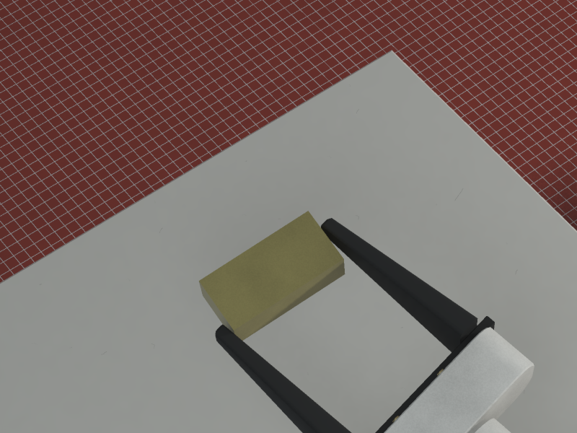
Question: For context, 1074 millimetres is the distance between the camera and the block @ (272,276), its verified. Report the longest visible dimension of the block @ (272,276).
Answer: 72 millimetres

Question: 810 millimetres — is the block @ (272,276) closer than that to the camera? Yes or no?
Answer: no

